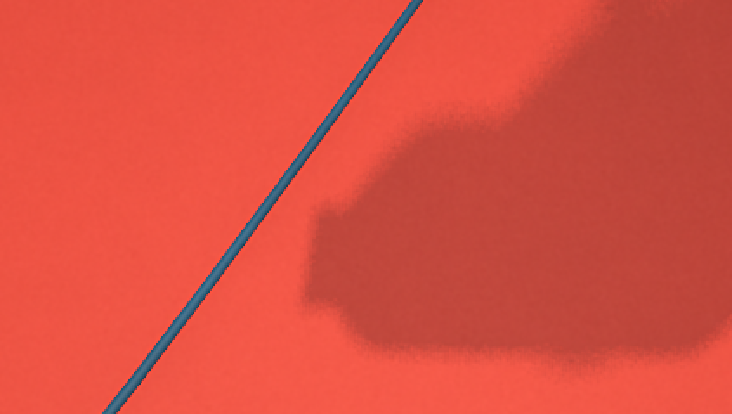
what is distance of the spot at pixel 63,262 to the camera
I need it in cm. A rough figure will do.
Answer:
The spot at pixel 63,262 sits 21 centimeters from the camera.
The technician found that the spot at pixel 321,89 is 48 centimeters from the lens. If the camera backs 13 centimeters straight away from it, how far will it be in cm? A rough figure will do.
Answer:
Going by the figure you gave, it's 61 centimeters.
